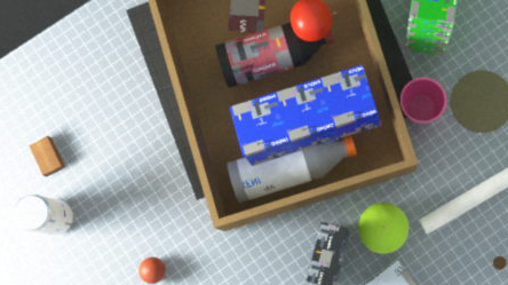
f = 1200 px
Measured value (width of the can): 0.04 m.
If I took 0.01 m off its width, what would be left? 0.03 m
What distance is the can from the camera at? 1.32 m
